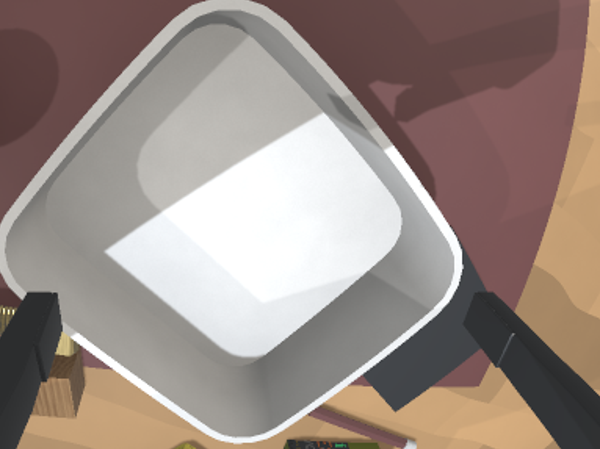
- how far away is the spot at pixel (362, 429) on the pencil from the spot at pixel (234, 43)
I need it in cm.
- Around 23.1 cm
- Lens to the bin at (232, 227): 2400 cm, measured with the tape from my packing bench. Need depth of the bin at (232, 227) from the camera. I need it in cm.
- It looks closer to 20.6 cm, so I'd double-check that 2400 cm.
